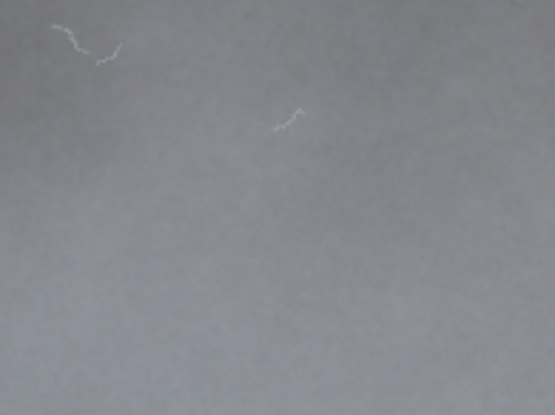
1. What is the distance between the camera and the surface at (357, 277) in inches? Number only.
8.7
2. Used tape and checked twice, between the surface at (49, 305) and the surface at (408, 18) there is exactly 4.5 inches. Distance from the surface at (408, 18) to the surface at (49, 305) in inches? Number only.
4.5
